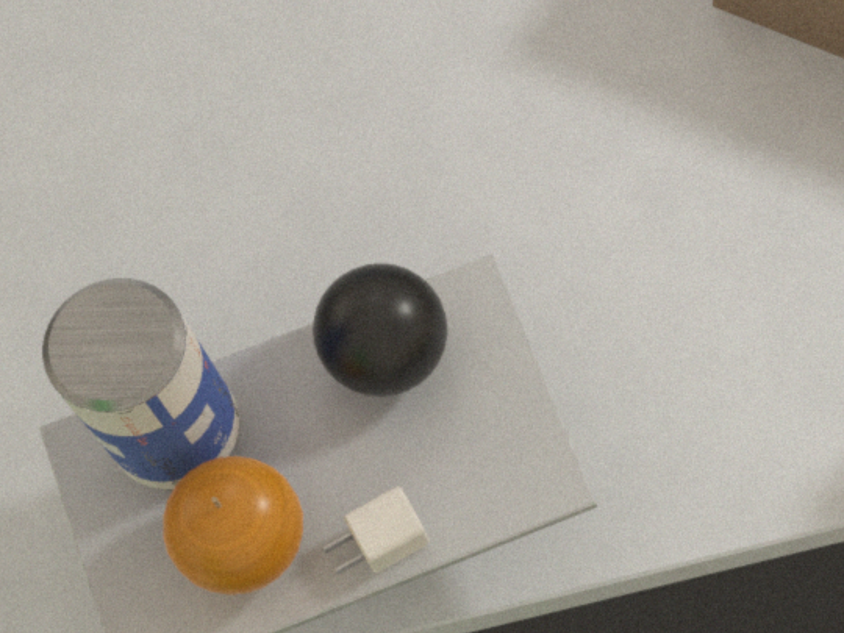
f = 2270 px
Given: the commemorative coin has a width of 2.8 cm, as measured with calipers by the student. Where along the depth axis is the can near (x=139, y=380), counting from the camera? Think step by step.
Physical span: about 6.3 cm
Edge pixels: (81, 418), (200, 343)
Span in the image = sqrt((200 - 81)^2 + (418 - 343)^2) = 141 px
Depth = focal length * physical span / span in the image = 2270 * 6.3 / 141 = 101.4 cm
